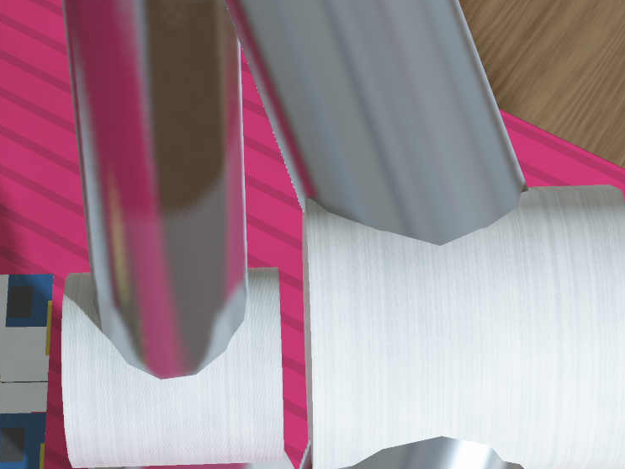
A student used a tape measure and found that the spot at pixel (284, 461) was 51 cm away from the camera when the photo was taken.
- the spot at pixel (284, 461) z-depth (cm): 51
